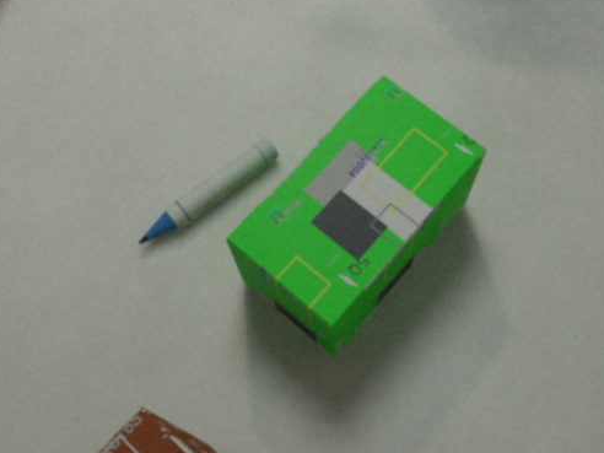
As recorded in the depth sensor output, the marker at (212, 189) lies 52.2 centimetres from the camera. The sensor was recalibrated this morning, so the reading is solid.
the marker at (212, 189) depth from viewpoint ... 52.2 centimetres
